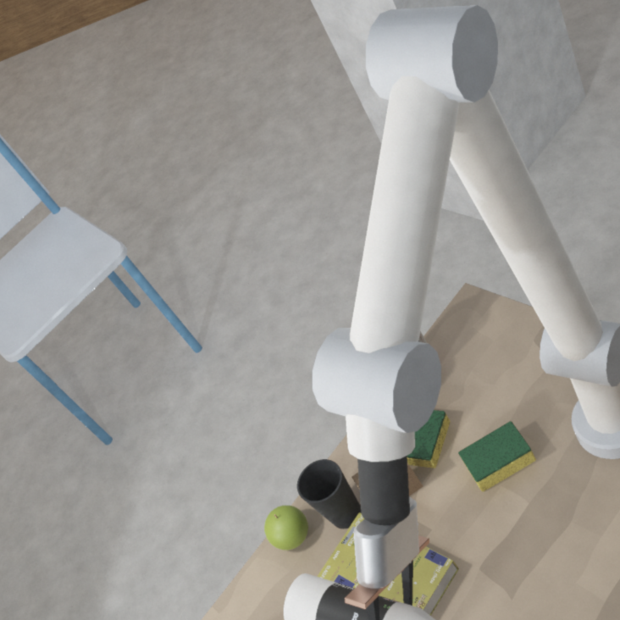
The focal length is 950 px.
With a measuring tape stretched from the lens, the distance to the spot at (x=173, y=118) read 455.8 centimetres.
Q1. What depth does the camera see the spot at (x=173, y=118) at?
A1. 455.8 centimetres

